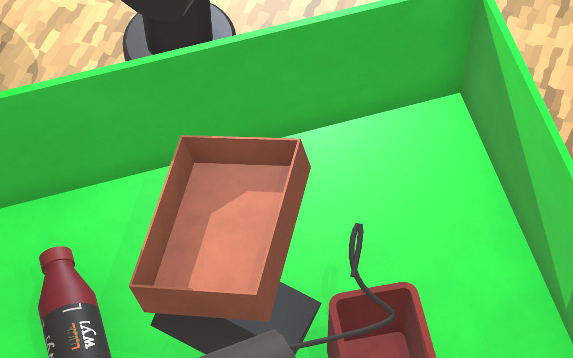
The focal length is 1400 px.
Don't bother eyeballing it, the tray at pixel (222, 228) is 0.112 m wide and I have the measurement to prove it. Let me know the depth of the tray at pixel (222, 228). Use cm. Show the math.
Real span: about 11.2 cm (given)
Edge pixels: (156, 207), (289, 243)
Apparent span = sqrt((289 - 156)^2 + (243 - 207)^2) = 138 px
Depth = focal length * real span / apparent span = 1400 * 11.2 / 138 = 113.6 cm
